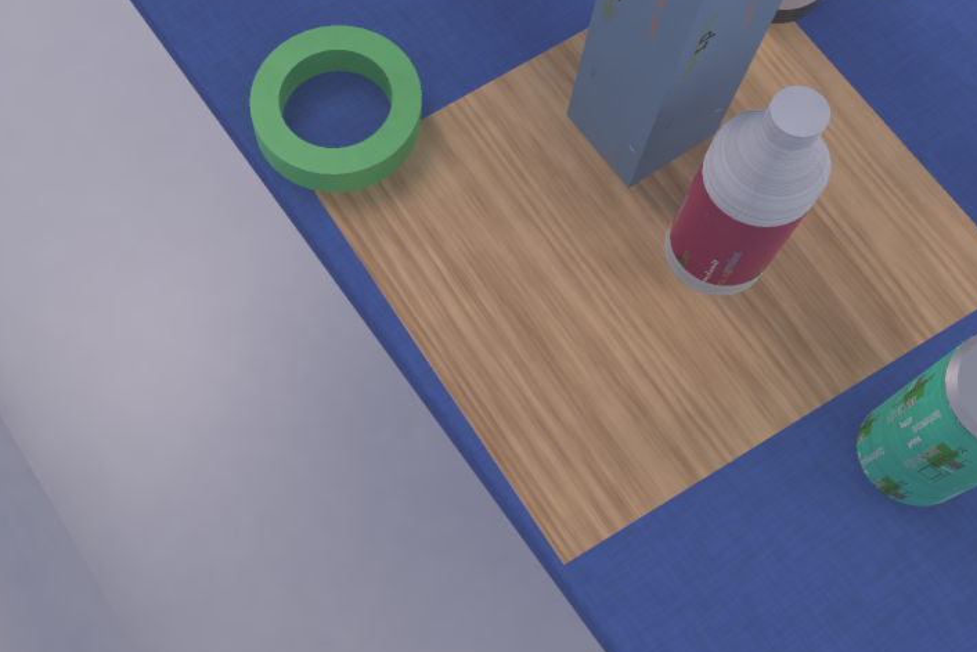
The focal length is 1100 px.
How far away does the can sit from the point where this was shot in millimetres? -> Looks like 548 mm.
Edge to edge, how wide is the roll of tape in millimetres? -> Approximately 112 mm.
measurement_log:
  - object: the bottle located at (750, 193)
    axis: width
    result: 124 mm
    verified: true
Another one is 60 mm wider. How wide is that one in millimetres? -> Going by the figure you gave, it's 184 mm.
